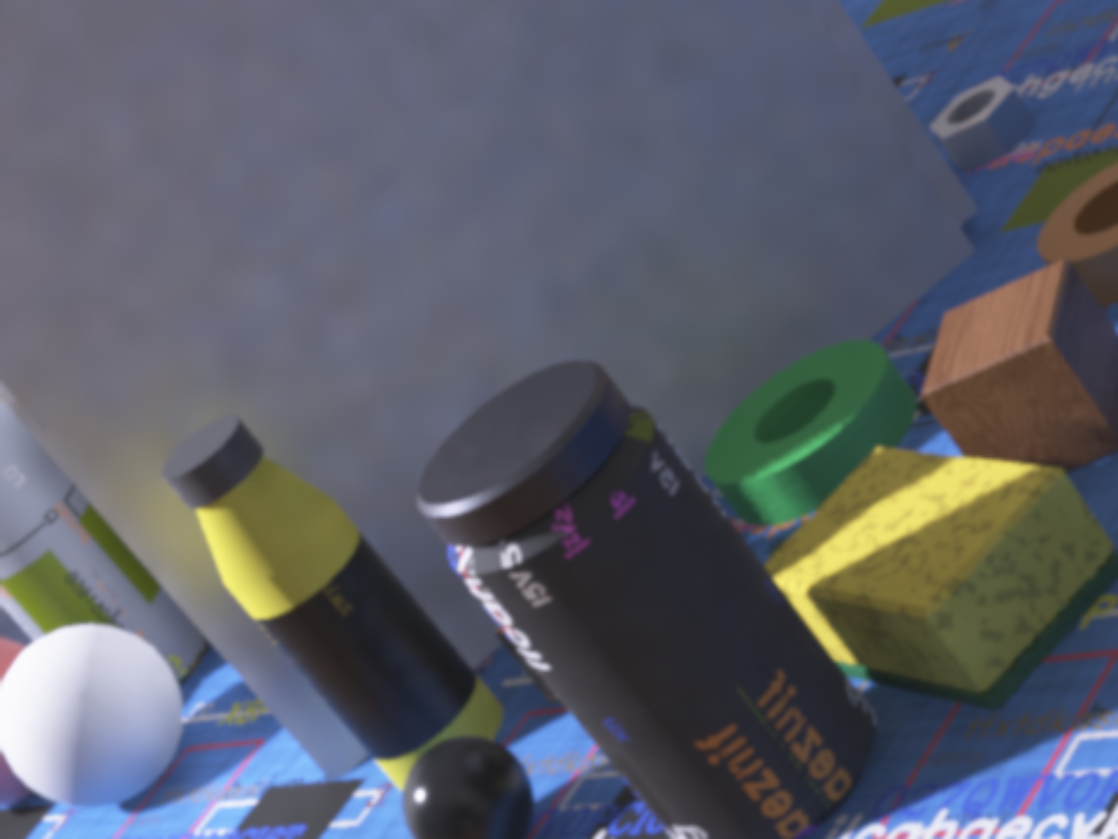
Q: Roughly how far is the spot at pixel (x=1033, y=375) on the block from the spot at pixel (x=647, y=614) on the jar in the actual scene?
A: ~15.9 centimetres
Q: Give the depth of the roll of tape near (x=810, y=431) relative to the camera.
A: ~100.2 centimetres
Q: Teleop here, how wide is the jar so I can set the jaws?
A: ~6.4 centimetres
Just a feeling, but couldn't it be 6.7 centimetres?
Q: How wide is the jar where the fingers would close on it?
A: ~6.4 centimetres
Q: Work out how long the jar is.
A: ~14.5 centimetres
